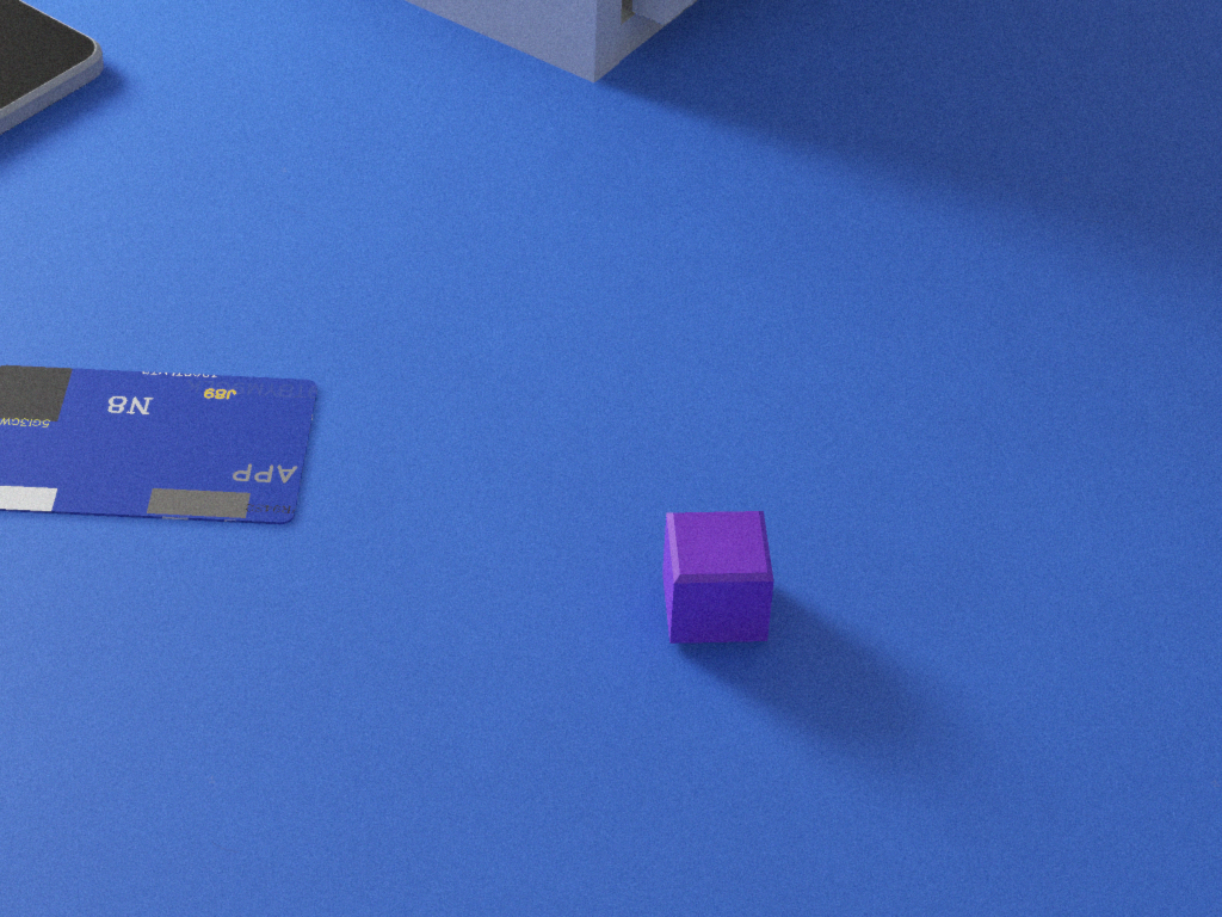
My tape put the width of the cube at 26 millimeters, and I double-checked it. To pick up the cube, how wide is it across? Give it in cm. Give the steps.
Physical size ≈ 2.6 cm (your figure)
No estimate is needed, so the answer is 2.6 cm.
